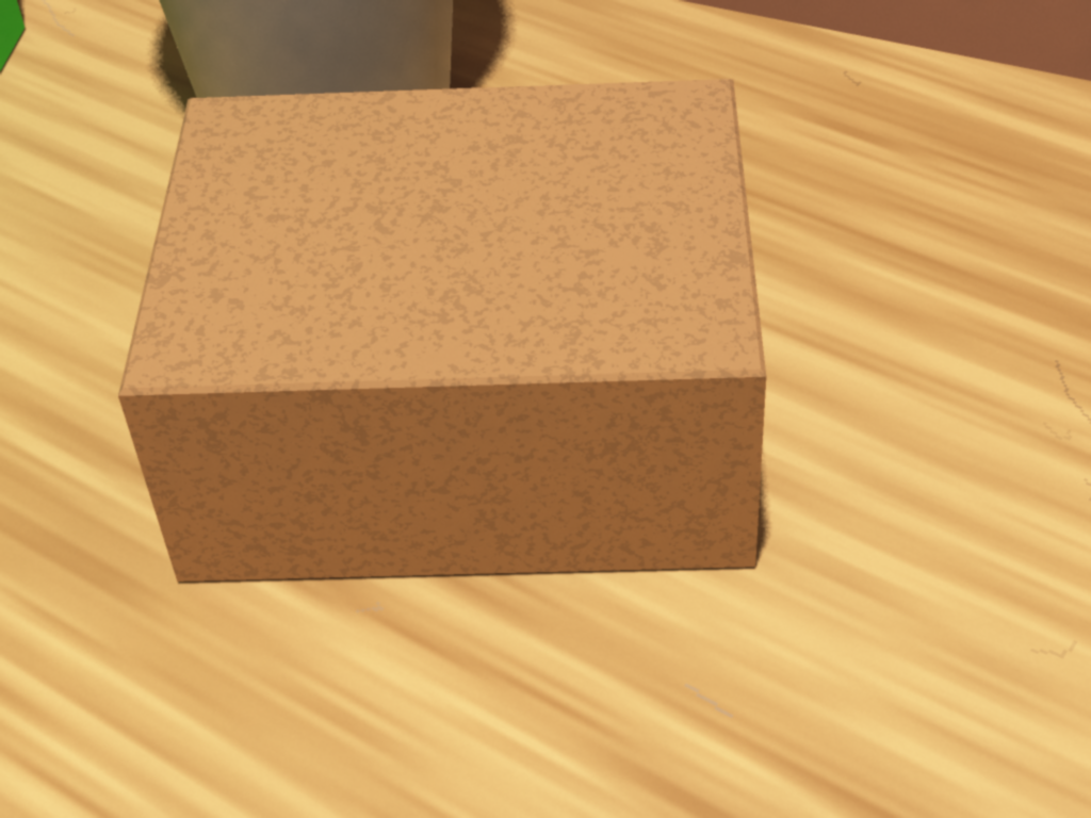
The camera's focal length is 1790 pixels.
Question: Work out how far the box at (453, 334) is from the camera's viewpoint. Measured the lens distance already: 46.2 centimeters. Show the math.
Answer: Distance from the camera ≈ 46.2 cm (from the question)
No estimate is needed, so the answer is 46.2 cm.
